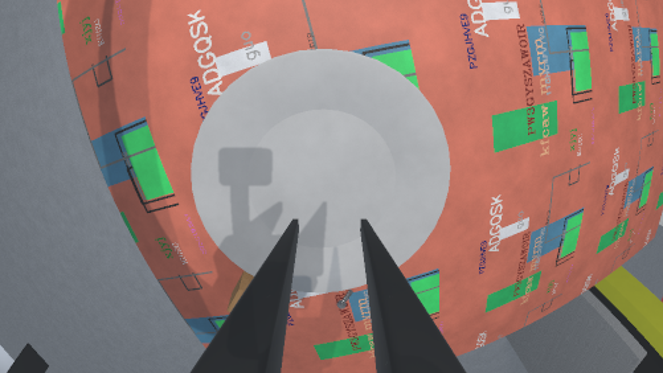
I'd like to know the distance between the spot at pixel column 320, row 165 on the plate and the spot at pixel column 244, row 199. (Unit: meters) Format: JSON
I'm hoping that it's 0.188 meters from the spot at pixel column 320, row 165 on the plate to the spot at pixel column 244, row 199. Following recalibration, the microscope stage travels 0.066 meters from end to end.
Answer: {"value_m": 0.087}
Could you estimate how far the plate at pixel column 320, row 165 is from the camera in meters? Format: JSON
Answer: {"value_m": 0.292}
